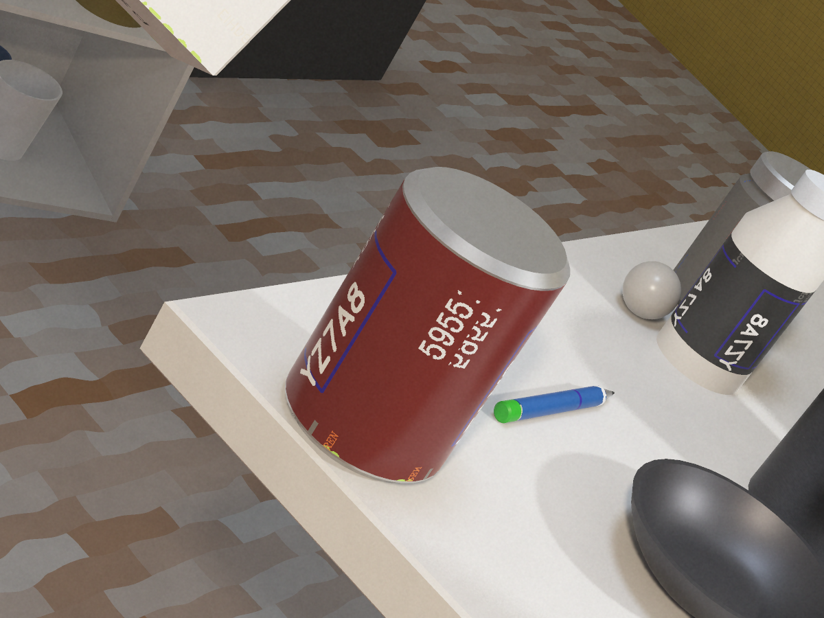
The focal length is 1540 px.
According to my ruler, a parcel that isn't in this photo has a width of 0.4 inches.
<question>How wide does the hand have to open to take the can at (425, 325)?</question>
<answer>Roughly 2.8 inches.</answer>
